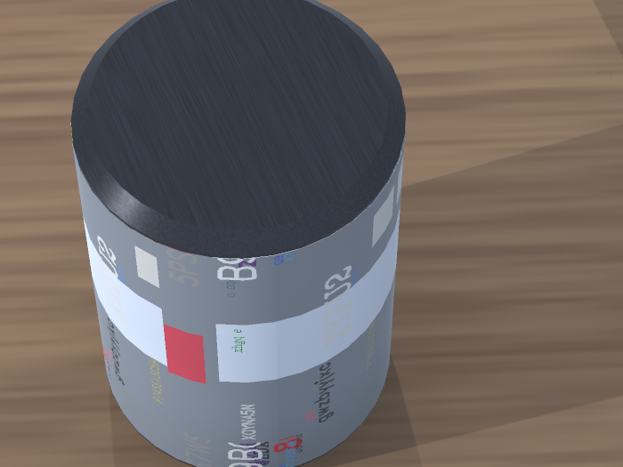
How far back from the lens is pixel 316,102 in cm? 47.5 cm
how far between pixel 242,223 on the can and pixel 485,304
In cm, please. 13.5 cm
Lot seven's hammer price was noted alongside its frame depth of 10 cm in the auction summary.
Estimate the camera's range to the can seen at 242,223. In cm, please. 45.8 cm
